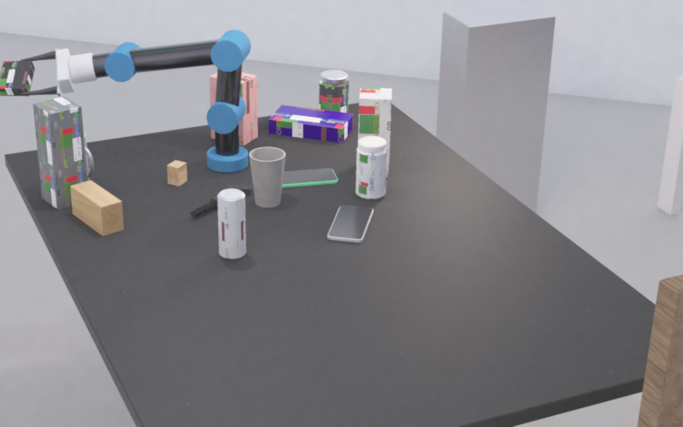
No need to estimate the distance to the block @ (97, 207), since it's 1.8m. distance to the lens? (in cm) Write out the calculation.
Depth: about 180.0 cm (from the question)
So the depth is 180.0 cm.
